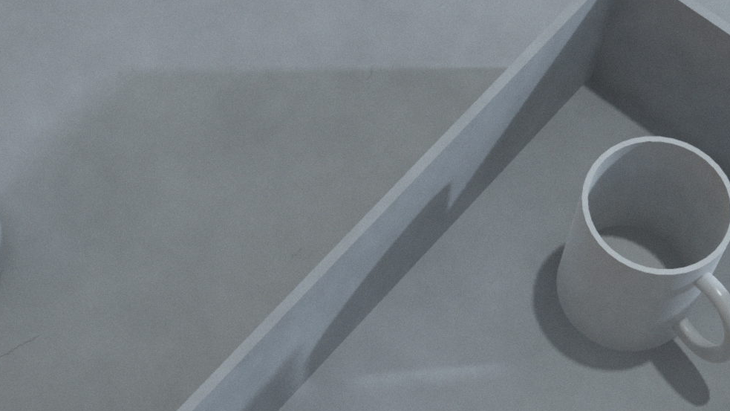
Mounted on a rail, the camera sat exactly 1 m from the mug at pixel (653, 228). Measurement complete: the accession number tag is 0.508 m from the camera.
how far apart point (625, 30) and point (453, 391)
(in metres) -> ~0.251 m
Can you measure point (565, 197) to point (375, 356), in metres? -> ~0.165 m
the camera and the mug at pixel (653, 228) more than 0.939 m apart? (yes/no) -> yes
